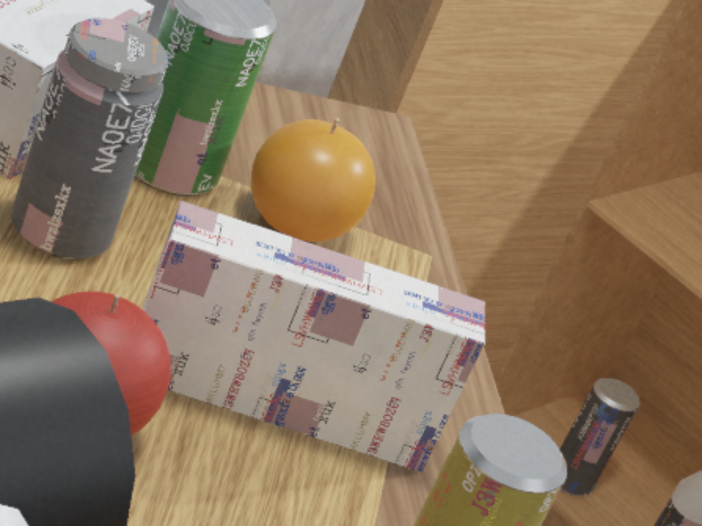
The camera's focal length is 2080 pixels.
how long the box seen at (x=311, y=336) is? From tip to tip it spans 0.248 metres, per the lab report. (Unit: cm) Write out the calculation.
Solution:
Physical size = 24.8 cm (your figure)
So the length is 24.8 cm.
